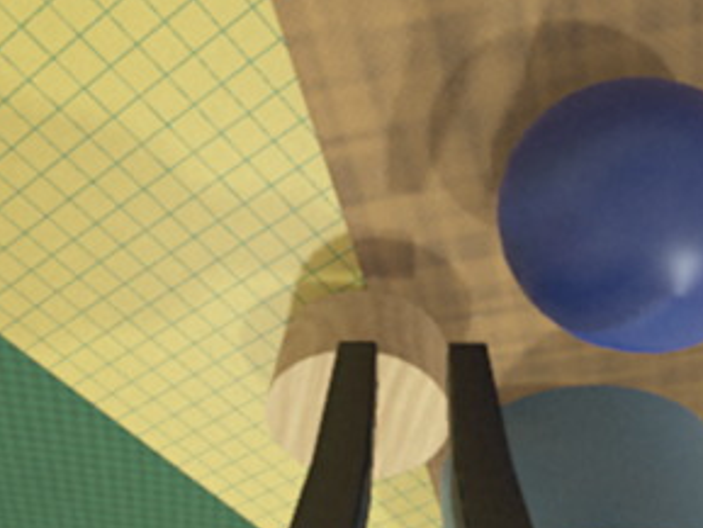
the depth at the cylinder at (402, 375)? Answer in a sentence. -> The depth is 17.7 cm.
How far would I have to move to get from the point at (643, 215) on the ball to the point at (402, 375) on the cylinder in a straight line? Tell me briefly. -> Approximately 8.4 cm.
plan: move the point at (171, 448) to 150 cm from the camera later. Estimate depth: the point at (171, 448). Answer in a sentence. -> It's roughly 24.4 cm from the lens.
